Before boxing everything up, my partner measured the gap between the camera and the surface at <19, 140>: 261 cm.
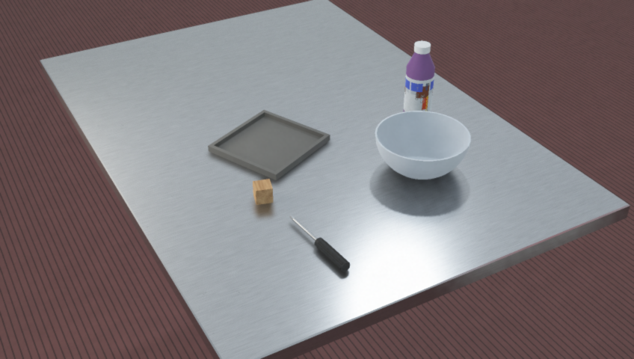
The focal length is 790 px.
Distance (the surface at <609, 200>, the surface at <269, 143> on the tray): 52 cm
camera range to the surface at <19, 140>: 261 cm
